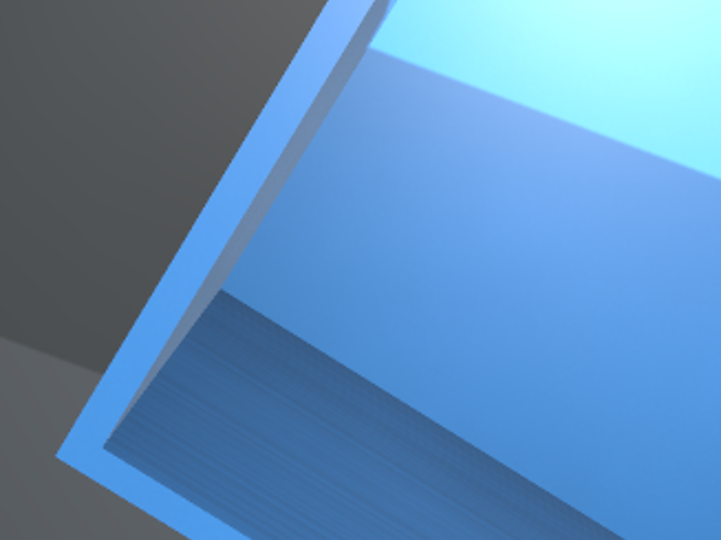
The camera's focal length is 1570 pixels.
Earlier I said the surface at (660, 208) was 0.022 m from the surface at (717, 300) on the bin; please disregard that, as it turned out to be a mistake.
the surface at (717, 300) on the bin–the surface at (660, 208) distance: 0.018 m
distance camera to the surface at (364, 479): 0.227 m
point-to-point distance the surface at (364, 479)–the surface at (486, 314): 0.038 m
